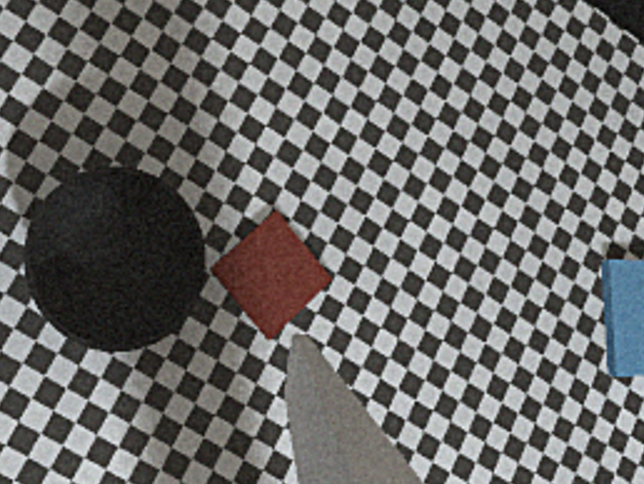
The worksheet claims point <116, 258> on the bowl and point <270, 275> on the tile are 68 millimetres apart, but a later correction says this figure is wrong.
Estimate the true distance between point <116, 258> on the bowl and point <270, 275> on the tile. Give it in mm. 81 millimetres
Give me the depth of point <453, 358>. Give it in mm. 478 millimetres
